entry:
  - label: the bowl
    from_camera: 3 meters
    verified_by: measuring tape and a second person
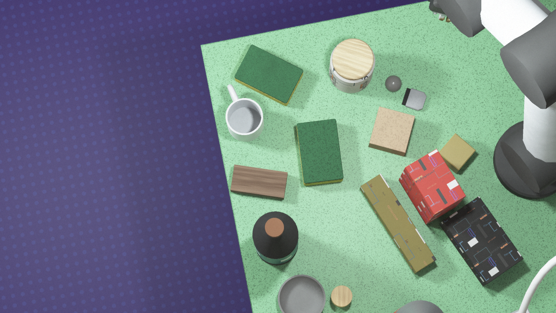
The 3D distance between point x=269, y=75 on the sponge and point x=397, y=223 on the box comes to 0.4 meters.
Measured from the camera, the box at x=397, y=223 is 2.98 meters away.
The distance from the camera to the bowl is 3 meters.
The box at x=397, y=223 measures 0.05 meters across.
